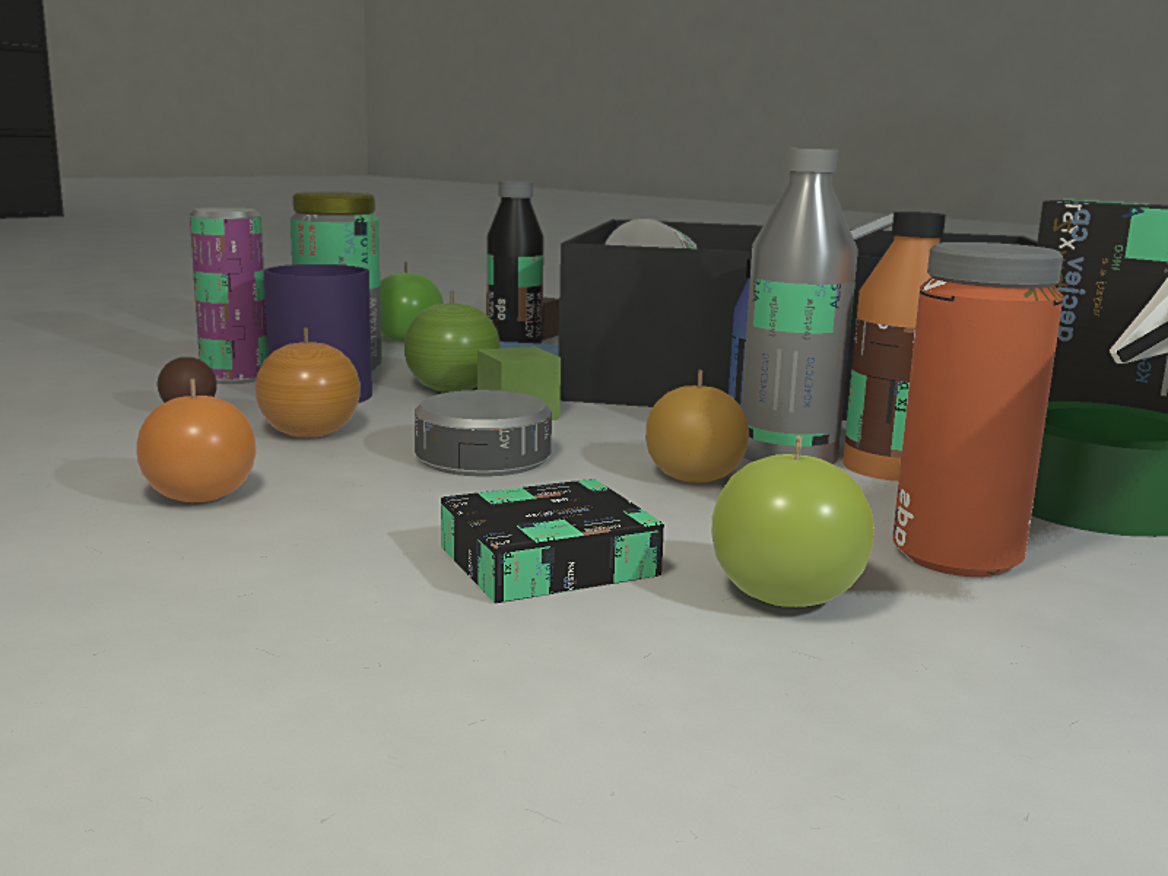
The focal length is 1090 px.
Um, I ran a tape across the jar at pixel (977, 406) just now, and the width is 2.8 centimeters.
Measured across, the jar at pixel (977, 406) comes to 2.8 centimeters.
